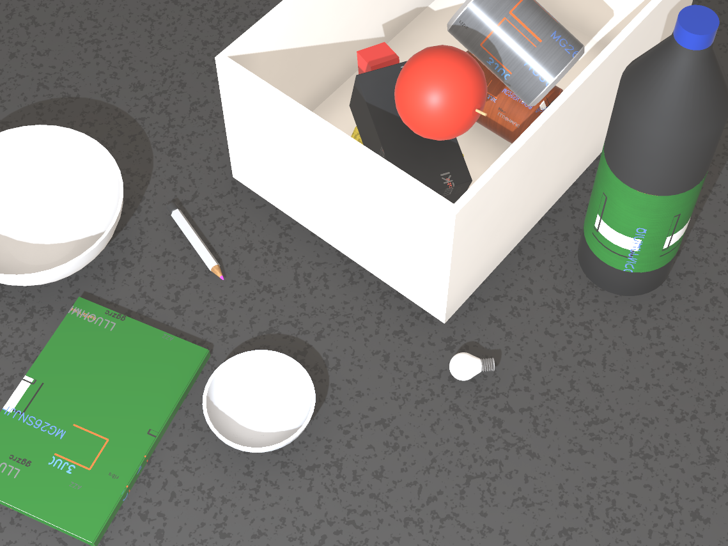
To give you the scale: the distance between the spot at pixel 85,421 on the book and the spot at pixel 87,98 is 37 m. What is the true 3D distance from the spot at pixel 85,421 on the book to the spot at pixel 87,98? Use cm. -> That 37 m doesn't fit this picture. I'd estimate 37 cm.
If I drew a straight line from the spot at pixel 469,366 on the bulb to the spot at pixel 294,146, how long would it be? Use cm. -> 24.3 cm
